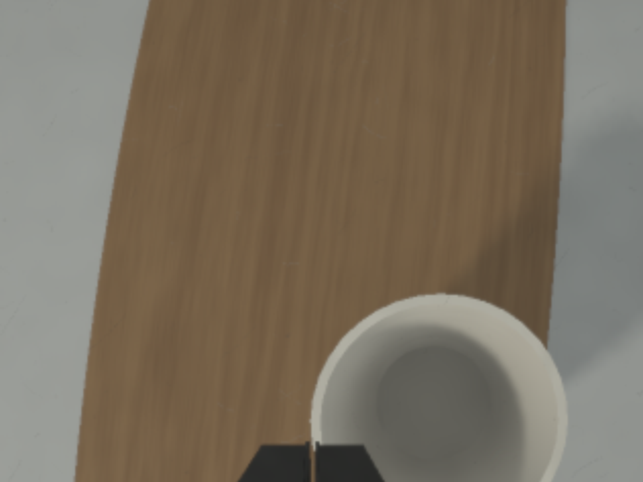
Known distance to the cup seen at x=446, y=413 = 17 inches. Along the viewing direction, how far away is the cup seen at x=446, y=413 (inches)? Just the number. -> 17
